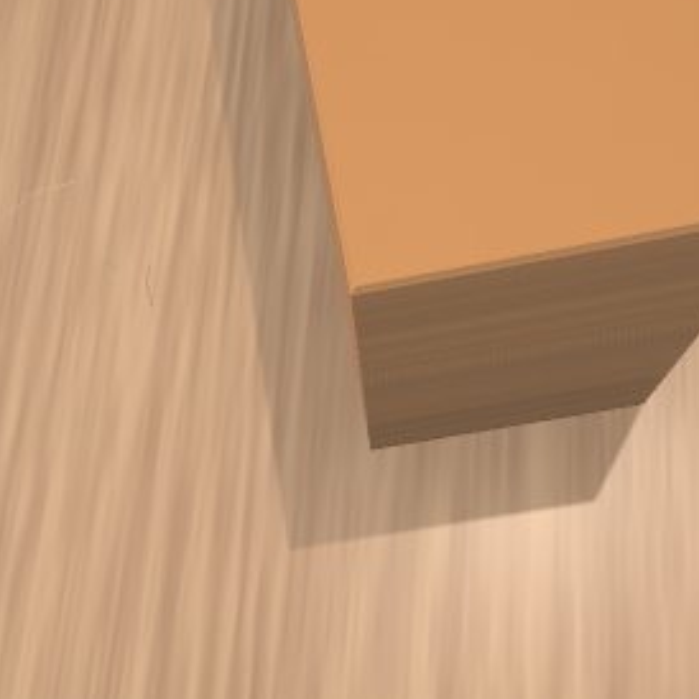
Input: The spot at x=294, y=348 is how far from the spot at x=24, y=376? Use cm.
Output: 6.4 centimetres
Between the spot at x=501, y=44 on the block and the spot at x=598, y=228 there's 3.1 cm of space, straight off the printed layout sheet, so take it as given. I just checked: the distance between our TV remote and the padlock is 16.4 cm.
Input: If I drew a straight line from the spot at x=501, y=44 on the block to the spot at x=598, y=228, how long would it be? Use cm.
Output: 3.1 centimetres
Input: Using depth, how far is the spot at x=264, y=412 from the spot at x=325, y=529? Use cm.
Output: 2.9 centimetres
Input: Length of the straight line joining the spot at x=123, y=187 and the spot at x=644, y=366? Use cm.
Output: 12.8 centimetres
